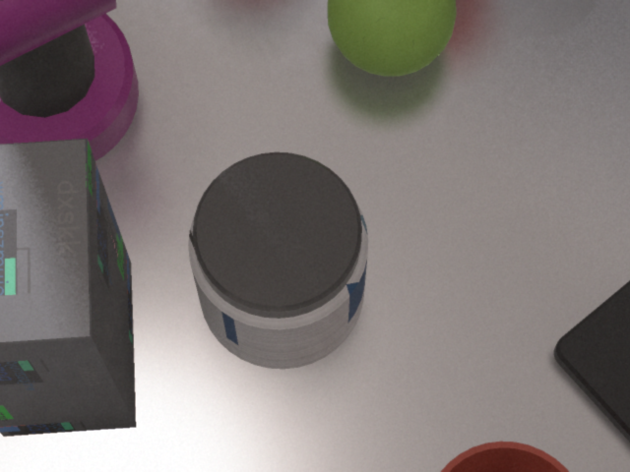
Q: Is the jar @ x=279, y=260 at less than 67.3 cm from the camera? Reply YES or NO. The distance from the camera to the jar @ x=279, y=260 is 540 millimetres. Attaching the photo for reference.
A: YES
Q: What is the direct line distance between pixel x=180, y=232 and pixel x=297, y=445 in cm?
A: A string stretched from pixel x=180, y=232 to pixel x=297, y=445 would measure 9.7 cm.
